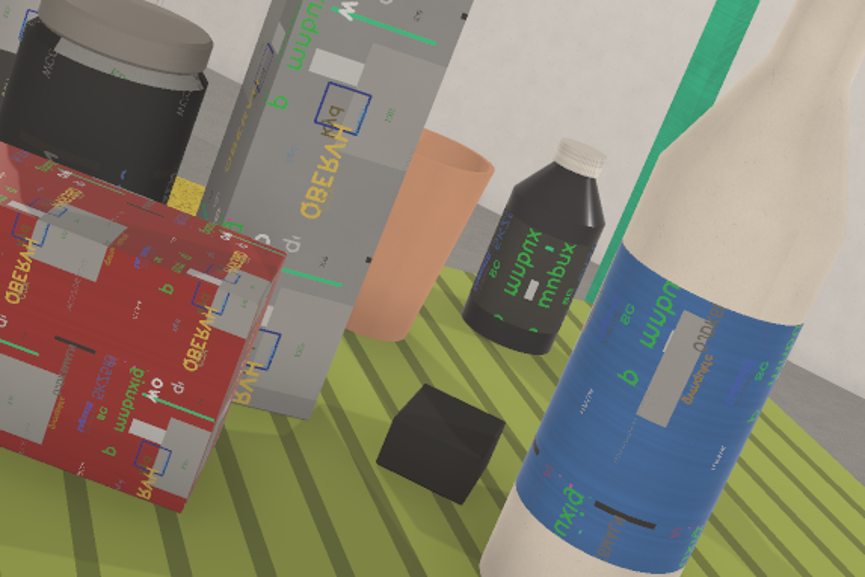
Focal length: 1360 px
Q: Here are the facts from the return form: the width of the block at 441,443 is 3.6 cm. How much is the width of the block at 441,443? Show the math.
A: Actual size ≈ 3.6 cm (as stated)
There's nothing to calculate: the width is 3.6 cm.
